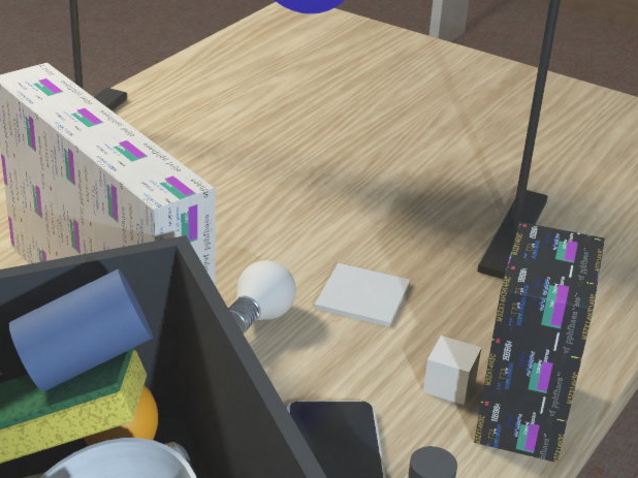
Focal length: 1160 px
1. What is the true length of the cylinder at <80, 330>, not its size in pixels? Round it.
The overall length of the cylinder at <80, 330> works out to 9 centimetres.
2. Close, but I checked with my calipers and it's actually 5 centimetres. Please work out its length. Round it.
The overall length of the cylinder at <80, 330> works out to 5 centimetres.
